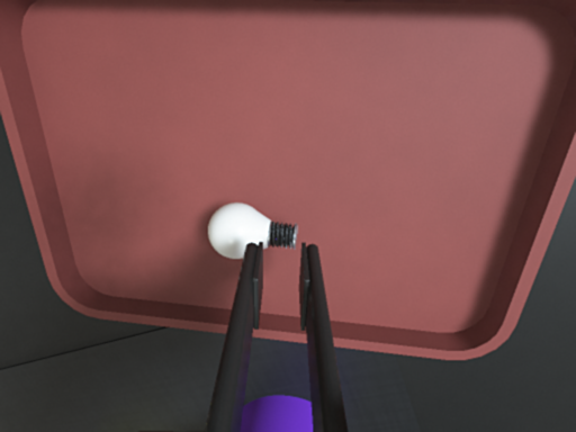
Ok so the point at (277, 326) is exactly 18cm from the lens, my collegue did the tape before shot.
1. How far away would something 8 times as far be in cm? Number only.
144
